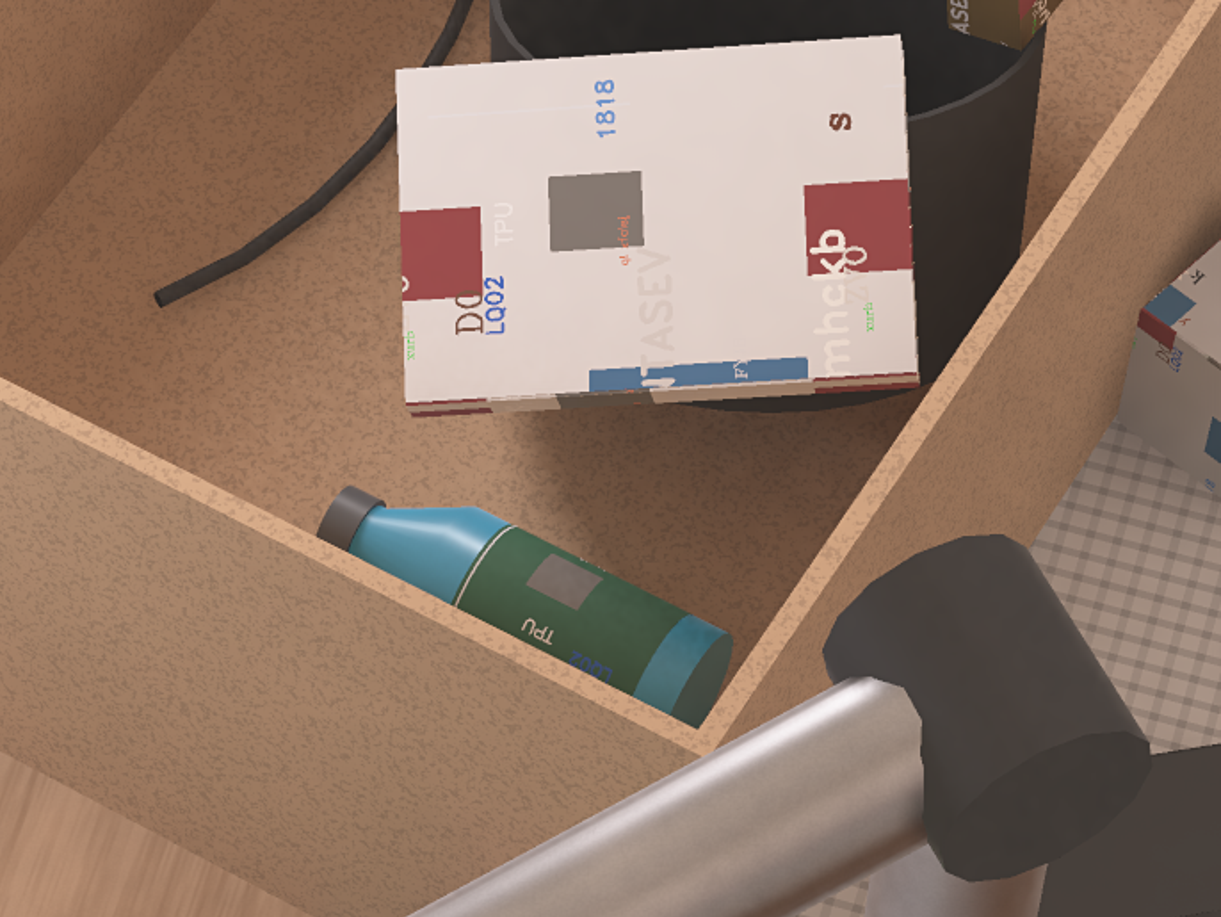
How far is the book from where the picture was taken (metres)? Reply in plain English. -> It's 1.88 m away.
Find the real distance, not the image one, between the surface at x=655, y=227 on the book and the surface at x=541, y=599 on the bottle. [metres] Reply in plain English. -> I'd say 0.15 m.
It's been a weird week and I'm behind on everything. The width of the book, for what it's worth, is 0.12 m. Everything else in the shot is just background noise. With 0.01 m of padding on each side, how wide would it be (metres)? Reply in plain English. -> That comes to 0.14 m.
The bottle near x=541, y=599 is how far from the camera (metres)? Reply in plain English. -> The depth is 1.92 m.
